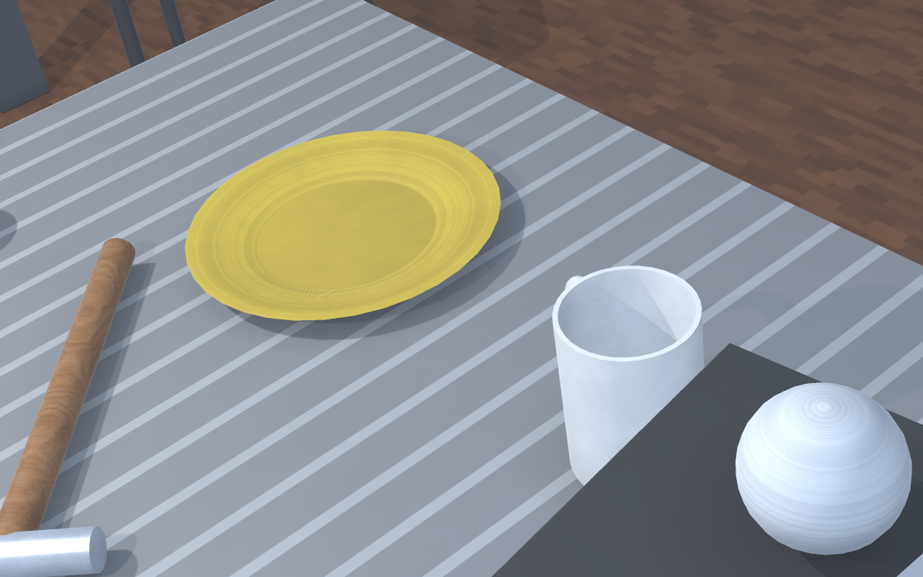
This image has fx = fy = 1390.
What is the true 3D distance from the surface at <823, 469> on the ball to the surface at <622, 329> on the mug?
~0.373 metres
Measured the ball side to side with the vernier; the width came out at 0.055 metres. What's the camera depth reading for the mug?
~0.806 metres
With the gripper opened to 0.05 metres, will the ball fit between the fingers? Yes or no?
no
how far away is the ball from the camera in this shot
~0.435 metres
